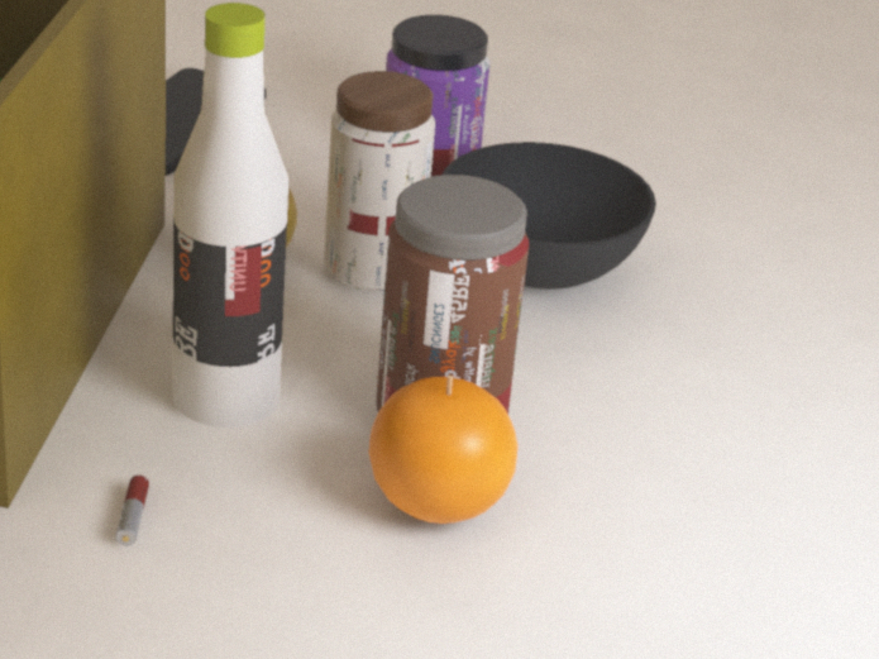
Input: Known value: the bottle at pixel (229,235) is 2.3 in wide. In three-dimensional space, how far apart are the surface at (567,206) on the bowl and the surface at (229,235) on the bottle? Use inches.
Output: 13 in
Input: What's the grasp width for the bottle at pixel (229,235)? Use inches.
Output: 2.3 in
